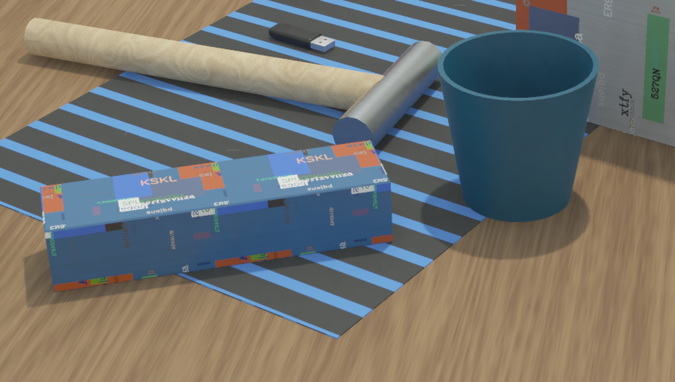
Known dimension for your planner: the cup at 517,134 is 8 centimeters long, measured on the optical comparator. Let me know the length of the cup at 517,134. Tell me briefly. You said it's 8 centimeters.
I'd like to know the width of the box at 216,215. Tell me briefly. 4.3 centimeters wide.
